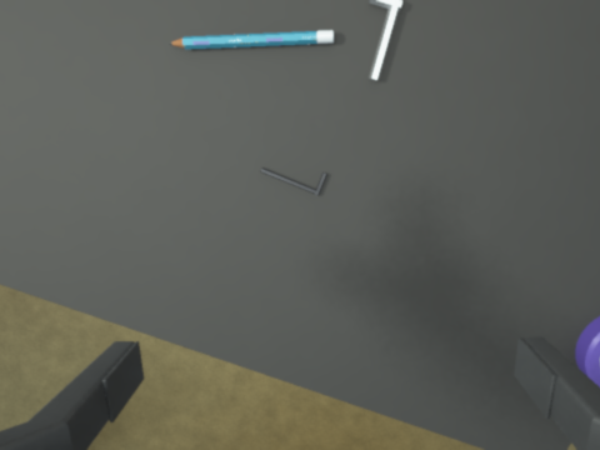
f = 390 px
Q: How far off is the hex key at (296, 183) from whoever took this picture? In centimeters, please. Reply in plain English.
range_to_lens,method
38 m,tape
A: 38 m can't be right. It looks like about 38 cm.
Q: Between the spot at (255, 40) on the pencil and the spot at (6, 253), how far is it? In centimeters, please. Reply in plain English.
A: About 34 cm, straight-line.
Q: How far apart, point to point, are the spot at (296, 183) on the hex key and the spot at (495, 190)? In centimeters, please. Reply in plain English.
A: I get 19 cm.
